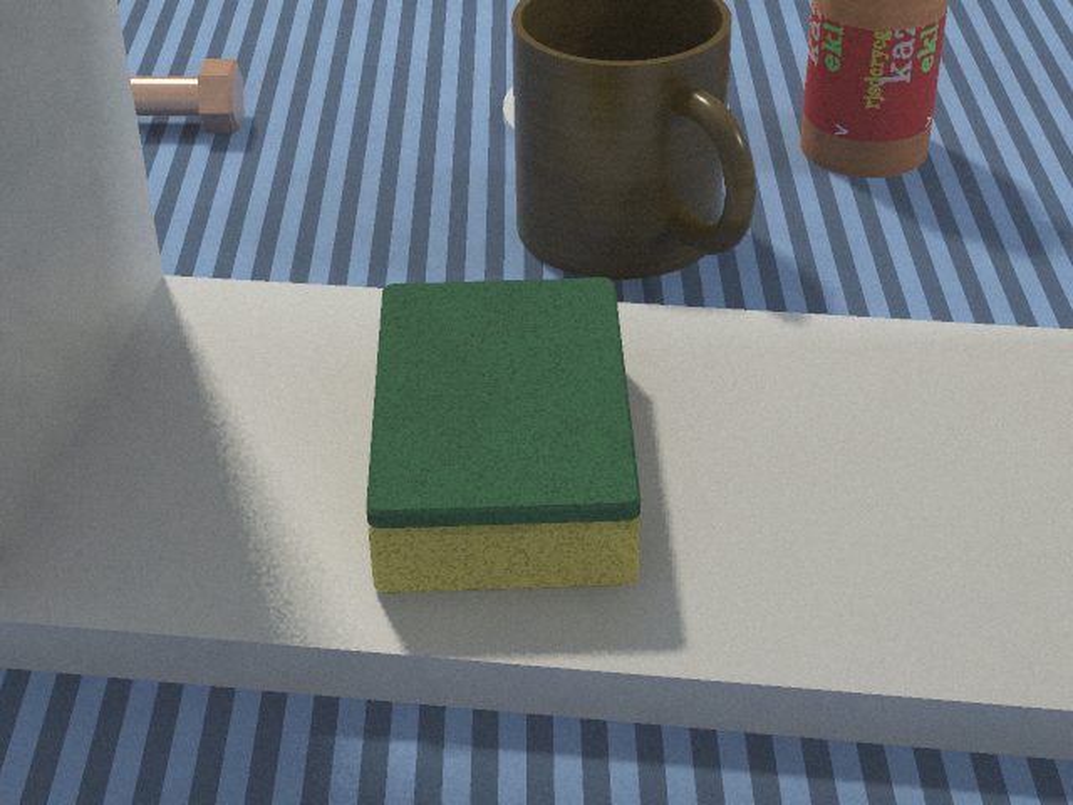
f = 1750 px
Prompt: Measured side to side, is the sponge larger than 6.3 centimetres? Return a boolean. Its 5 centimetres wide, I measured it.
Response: false

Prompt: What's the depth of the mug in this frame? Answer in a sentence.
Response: The mug is at a depth of 41.9 centimetres.

